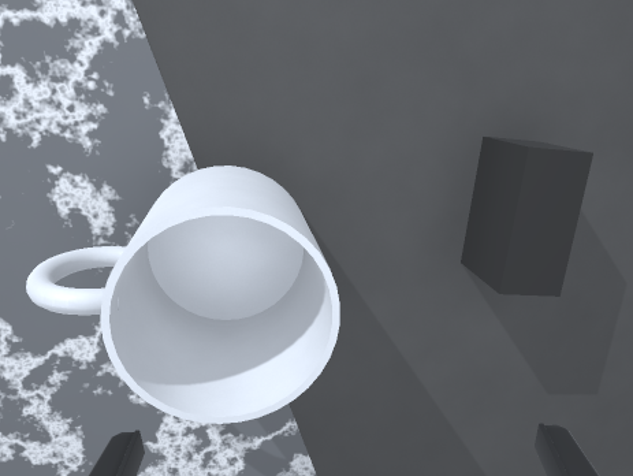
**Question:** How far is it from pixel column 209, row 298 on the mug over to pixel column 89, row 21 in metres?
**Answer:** about 0.146 m

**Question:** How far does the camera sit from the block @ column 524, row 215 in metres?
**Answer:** about 0.259 m

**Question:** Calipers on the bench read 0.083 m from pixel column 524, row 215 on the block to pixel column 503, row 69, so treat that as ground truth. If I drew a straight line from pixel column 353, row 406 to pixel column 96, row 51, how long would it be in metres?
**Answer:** about 0.238 m

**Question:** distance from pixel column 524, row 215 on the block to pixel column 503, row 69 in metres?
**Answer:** 0.083 m

